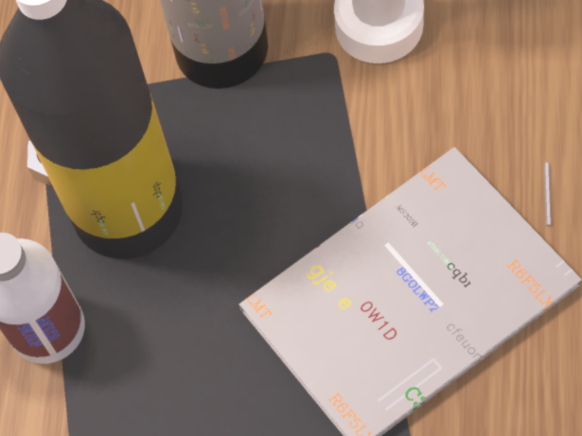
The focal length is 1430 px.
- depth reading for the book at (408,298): 104.6 cm
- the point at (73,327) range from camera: 103.6 cm
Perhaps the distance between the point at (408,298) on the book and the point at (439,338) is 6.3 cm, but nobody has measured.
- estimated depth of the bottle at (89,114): 88.4 cm
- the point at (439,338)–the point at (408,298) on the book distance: 3.7 cm
